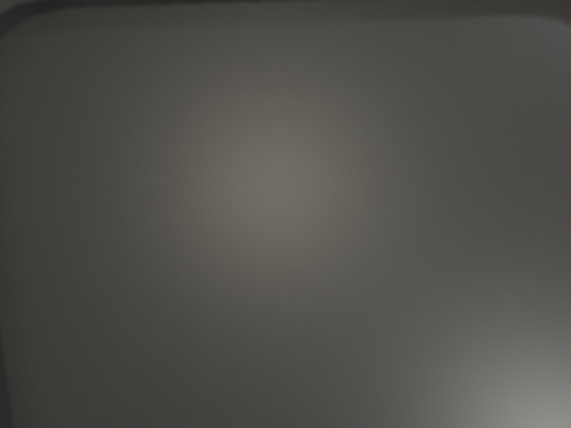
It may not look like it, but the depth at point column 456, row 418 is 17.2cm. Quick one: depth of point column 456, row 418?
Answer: 17.2cm
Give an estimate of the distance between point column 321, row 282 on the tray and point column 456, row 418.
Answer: about 5.6cm
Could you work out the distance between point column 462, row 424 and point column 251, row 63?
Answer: about 11.6cm
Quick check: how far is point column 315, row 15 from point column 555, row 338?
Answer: about 10.9cm
